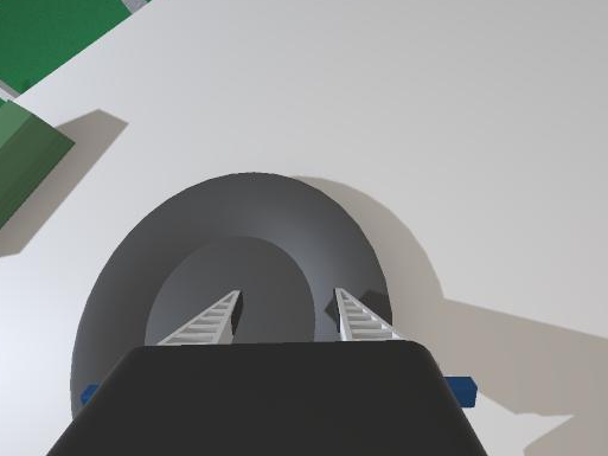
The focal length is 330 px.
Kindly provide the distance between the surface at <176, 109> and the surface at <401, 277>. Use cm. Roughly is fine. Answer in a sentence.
In the real scene, the surface at <176, 109> and the surface at <401, 277> are separated by 26 cm, point to point.
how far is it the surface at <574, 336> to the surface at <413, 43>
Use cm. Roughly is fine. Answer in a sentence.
Measured point to point, the surface at <574, 336> and the surface at <413, 43> are 23 cm apart.
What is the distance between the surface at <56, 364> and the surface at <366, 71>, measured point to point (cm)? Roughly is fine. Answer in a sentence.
The straight-line distance between the surface at <56, 364> and the surface at <366, 71> is 32 cm.
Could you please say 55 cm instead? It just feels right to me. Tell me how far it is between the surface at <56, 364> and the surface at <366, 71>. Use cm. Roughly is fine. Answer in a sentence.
The direct distance between the surface at <56, 364> and the surface at <366, 71> works out to 32 cm.
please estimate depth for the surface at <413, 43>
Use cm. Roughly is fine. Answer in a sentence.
The distance between the lens and the surface at <413, 43> is 26 cm.
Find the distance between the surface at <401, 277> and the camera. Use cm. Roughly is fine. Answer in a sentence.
The depth of the surface at <401, 277> is 19 cm.
